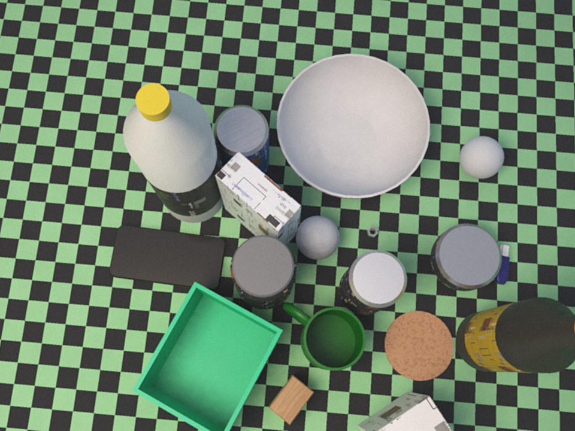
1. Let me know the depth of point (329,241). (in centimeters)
80.5 centimetres.
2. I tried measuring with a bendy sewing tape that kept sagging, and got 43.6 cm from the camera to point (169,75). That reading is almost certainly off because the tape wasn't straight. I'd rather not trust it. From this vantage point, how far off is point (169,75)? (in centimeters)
I'd say 90.7 centimetres.
